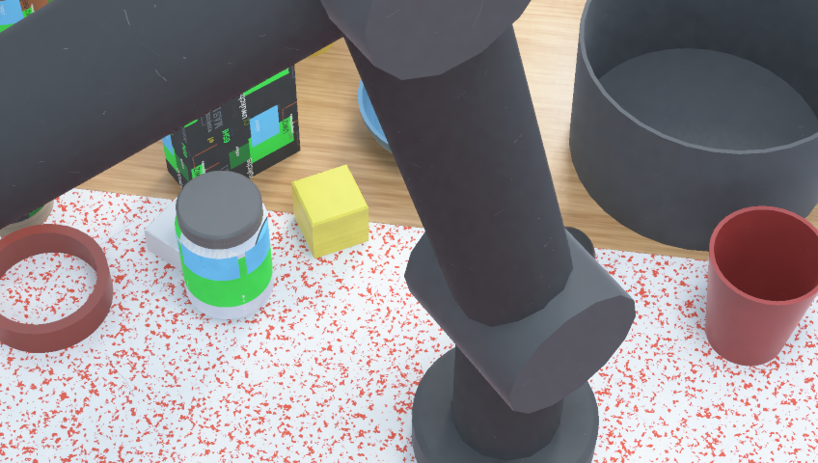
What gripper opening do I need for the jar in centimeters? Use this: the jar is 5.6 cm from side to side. 5.6
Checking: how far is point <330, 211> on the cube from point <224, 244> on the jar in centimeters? 9.7
